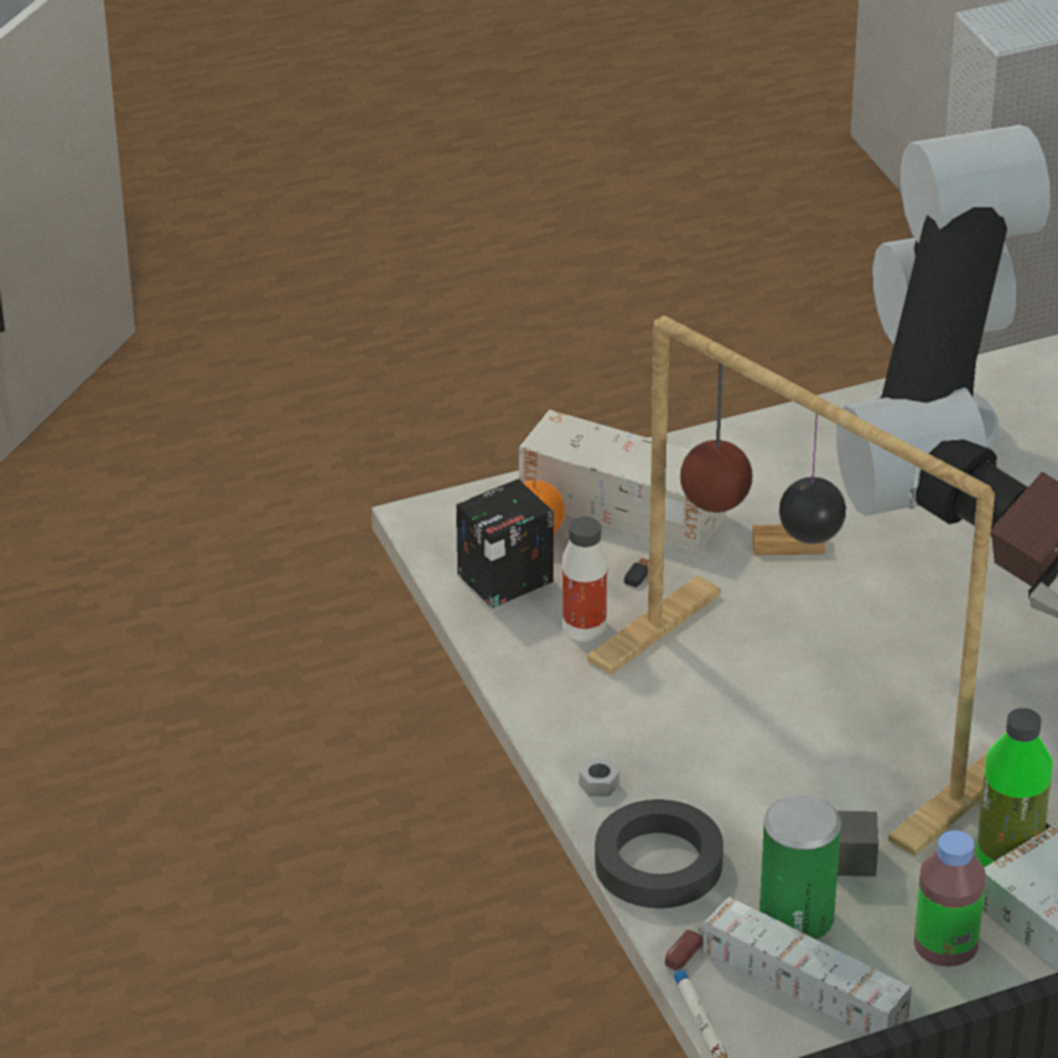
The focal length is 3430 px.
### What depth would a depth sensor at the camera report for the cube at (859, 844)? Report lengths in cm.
302

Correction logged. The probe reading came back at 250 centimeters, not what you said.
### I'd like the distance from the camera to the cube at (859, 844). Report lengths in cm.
250

